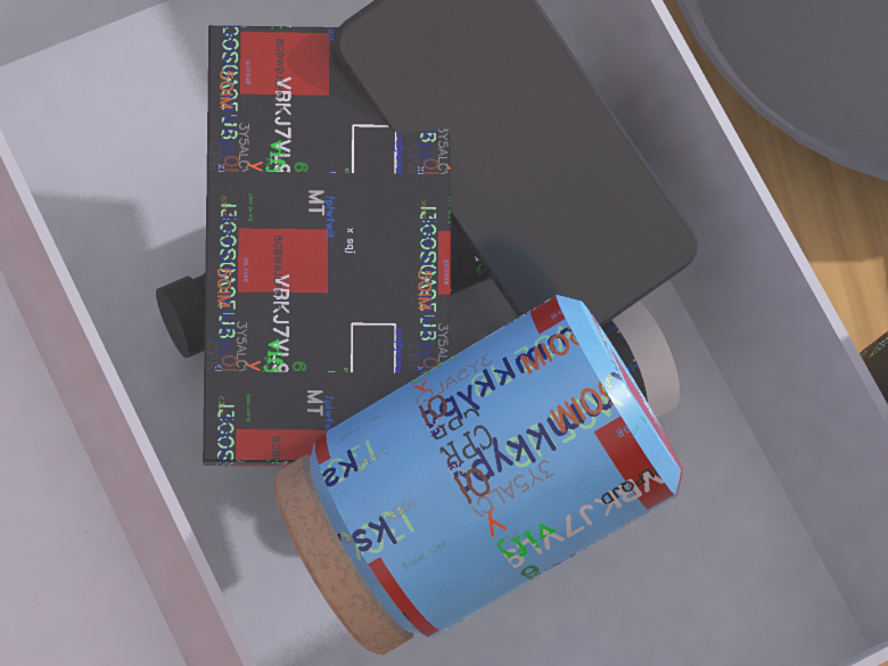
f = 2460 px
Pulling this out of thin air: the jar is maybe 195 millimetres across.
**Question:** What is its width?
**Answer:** My estimate is 79 millimetres.

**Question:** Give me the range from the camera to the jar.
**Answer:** About 820 millimetres.

